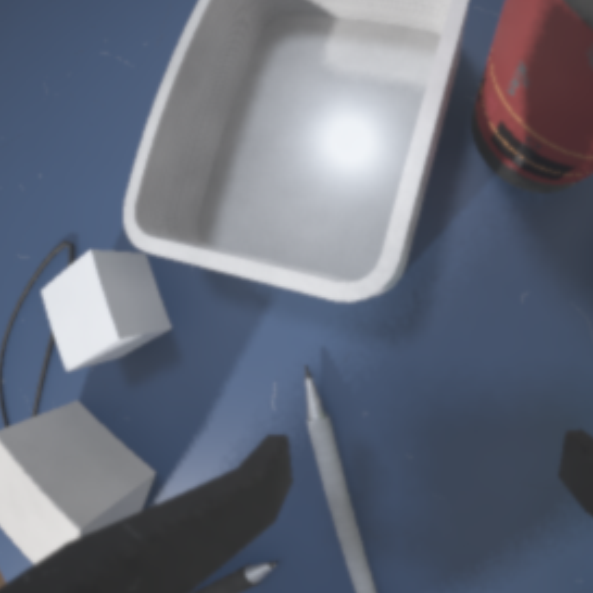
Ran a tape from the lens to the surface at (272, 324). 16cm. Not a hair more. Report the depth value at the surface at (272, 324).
Depth: 16cm.

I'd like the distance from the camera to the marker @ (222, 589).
Depth: 16.4cm.

